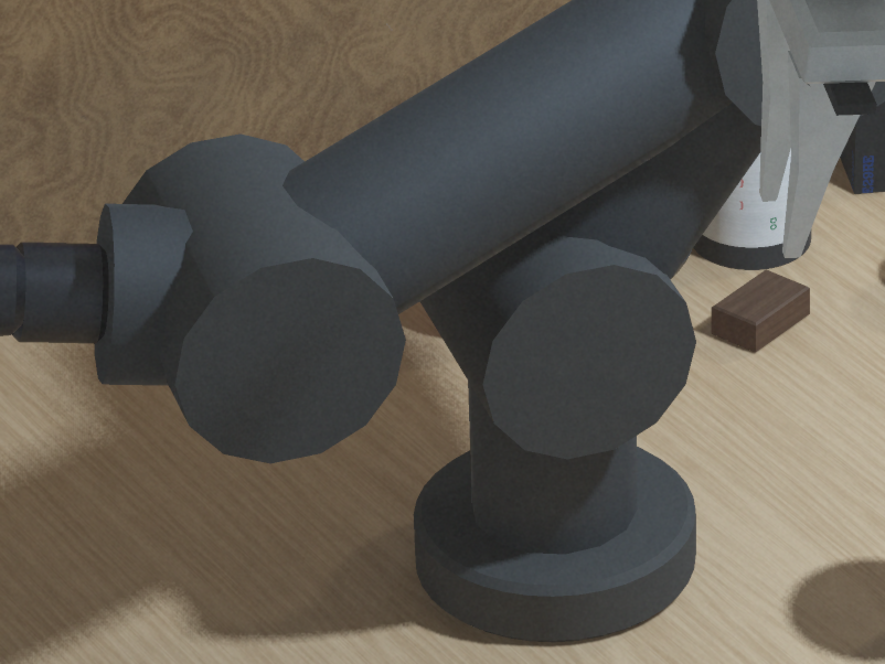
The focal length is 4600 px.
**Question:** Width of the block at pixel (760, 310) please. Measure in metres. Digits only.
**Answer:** 0.03

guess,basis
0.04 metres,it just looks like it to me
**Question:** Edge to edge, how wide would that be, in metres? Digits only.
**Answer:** 0.03

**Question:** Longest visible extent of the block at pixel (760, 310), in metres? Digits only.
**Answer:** 0.05

